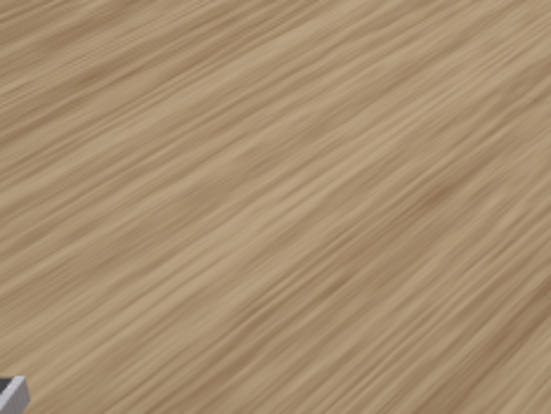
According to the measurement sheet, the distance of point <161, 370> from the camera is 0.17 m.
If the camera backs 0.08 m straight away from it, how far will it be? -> That comes to 0.25 m.
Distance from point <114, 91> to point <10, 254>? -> I get 0.061 m.
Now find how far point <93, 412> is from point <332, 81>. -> 0.115 m
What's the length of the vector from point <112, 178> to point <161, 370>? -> Straight line: 0.062 m.
